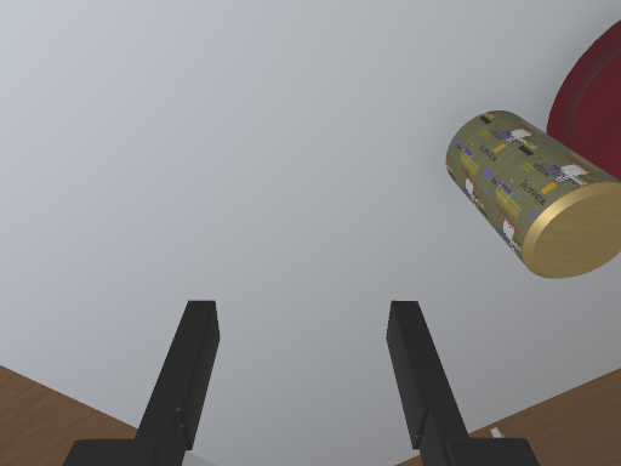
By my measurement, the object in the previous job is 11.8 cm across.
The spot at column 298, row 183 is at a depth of 32.1 cm.
